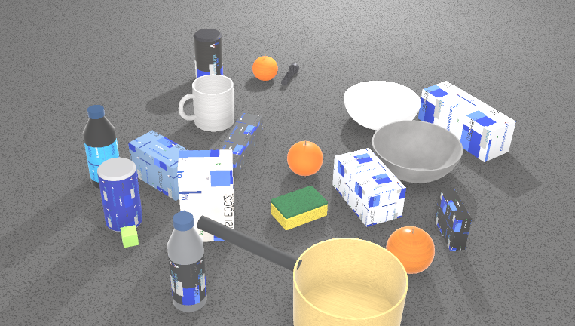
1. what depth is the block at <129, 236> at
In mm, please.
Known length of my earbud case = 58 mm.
1223 mm
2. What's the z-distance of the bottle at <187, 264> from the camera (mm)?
1059 mm
